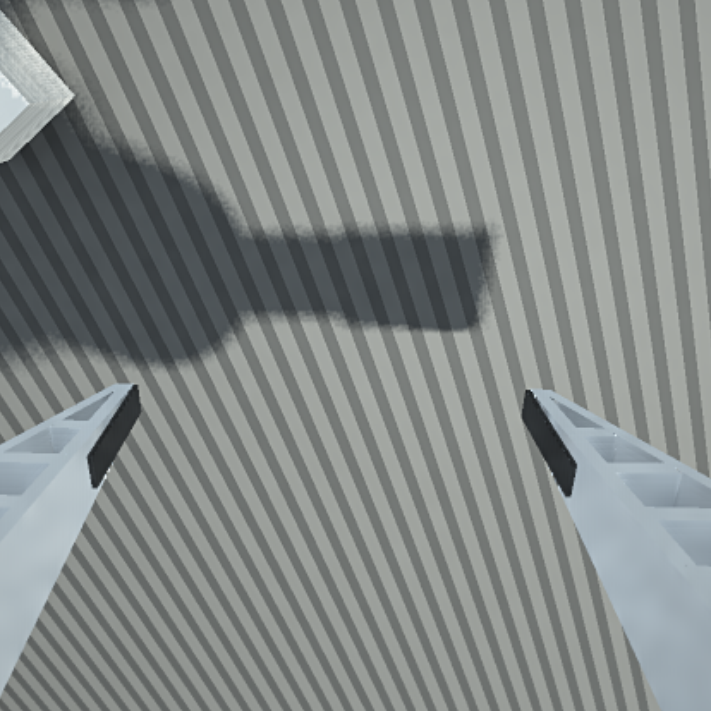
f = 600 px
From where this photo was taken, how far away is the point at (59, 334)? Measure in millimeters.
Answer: 176 mm.
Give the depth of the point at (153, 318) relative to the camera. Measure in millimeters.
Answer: 175 mm.
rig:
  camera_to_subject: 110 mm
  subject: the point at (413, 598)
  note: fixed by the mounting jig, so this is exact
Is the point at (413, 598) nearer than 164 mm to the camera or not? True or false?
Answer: True.
